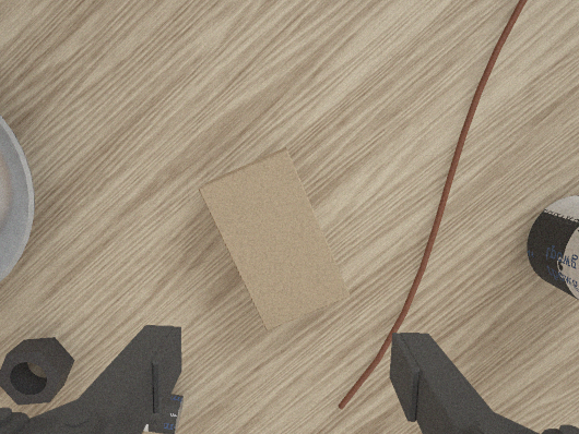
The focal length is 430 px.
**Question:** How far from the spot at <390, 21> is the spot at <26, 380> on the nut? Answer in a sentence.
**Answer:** Between the spot at <26, 380> on the nut and the spot at <390, 21>, the distance is 34.9 centimetres.

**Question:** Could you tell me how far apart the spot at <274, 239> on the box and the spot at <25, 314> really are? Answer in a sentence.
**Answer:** From the spot at <274, 239> on the box to the spot at <25, 314> it is 19.2 centimetres.

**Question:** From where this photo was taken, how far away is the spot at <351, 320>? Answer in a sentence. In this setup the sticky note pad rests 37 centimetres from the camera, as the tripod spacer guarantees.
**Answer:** The spot at <351, 320> has a depth from the camera of 31 centimetres.

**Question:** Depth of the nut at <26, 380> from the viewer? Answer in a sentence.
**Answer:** The range from the camera to the nut at <26, 380> is 30.3 centimetres.

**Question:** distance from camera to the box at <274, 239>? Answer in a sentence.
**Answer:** The range from the camera to the box at <274, 239> is 25.8 centimetres.

